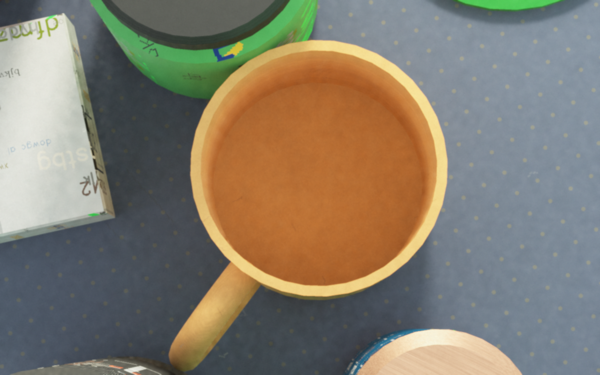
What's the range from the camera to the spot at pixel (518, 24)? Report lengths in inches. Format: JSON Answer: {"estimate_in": 26.5}
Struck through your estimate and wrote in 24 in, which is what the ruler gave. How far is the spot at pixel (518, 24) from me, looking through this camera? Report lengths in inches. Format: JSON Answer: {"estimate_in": 24}
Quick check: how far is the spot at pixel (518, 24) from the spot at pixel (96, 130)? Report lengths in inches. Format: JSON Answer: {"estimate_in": 5.3}
